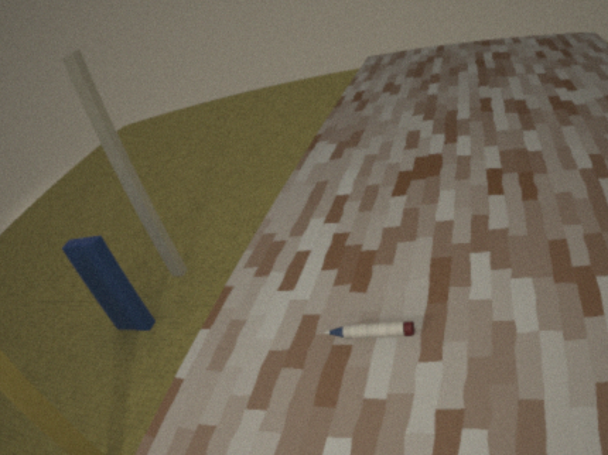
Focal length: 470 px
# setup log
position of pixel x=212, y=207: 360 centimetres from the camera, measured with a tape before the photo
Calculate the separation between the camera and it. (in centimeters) 360
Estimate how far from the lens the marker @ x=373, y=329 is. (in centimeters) 62.5
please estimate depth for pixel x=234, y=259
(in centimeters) 288.1
